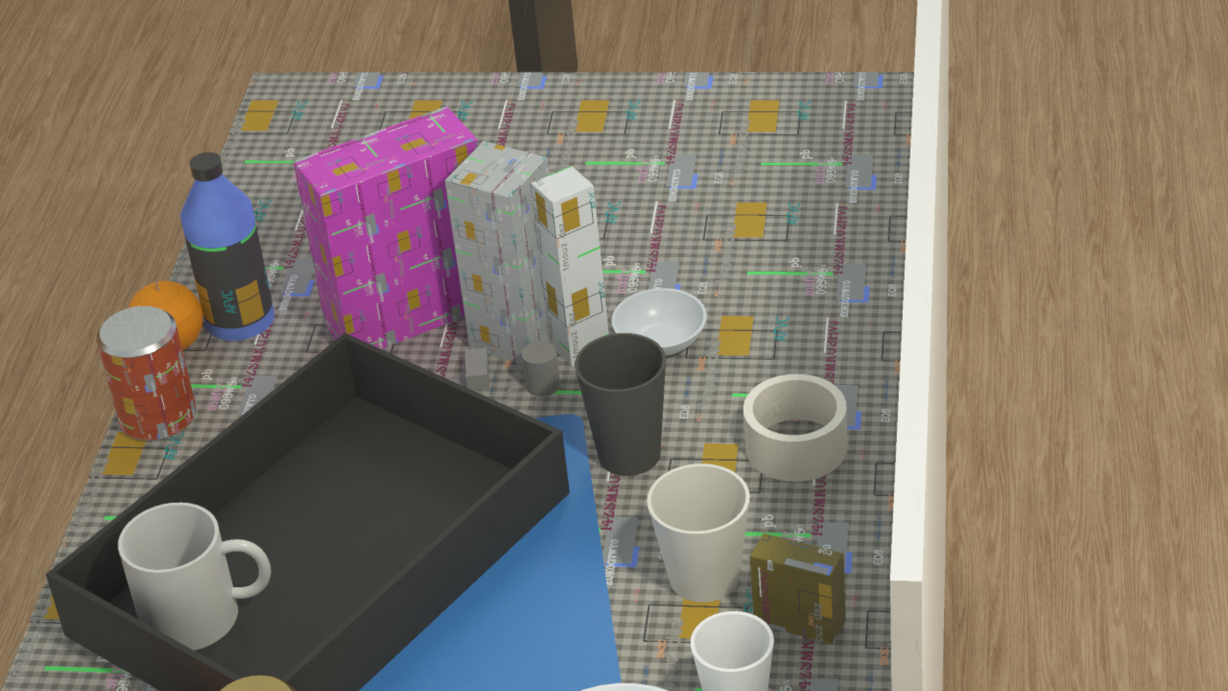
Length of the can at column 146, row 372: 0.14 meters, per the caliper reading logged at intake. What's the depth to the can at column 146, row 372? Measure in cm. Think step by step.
True span ≈ 14.0 cm (from the question)
Opposite edges: (129, 308), (164, 437)
Span in pixels = √((164 − 129)² + (437 − 308)²) = 134 px
Focal length ≈ 2520 px
Depth = focal length × true span / span in pixels = 2520 × 14.0 / 134 = 263.3 cm
